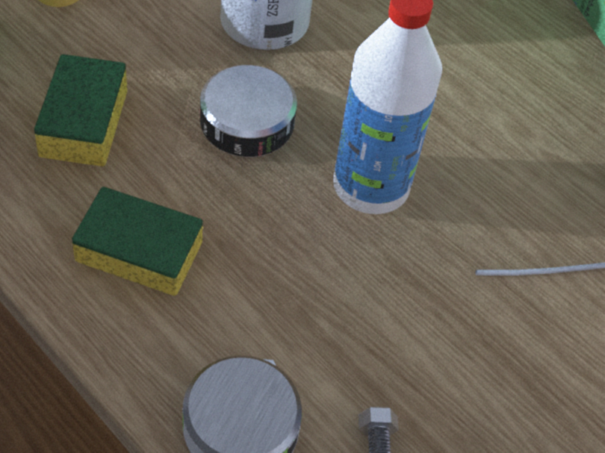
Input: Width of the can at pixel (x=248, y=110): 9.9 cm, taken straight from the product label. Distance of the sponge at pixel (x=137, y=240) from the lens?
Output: 103.7 cm
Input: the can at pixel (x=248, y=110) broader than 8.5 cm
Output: yes
